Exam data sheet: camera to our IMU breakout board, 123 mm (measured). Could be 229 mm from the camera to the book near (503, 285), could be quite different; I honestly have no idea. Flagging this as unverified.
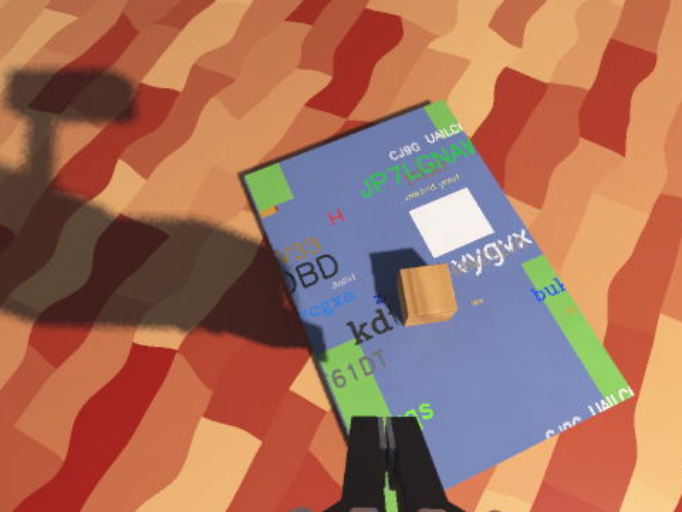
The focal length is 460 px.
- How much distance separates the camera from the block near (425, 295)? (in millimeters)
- Close to 219 mm.
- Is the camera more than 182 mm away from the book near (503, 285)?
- Yes.
